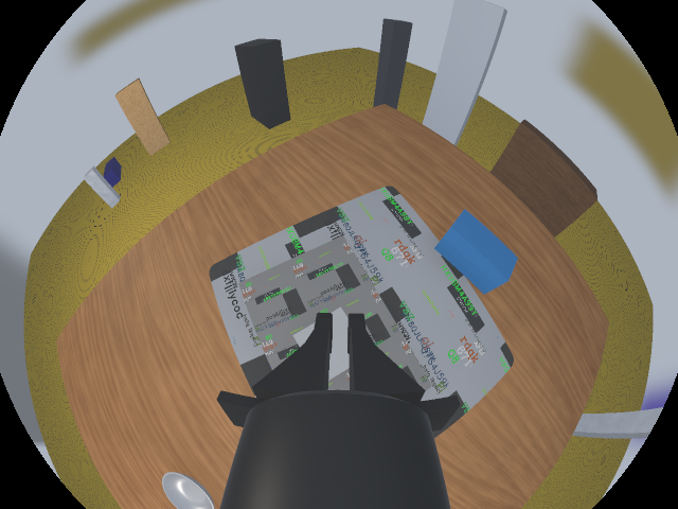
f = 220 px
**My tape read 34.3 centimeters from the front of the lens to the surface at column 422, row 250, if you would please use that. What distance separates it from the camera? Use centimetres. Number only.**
34.3

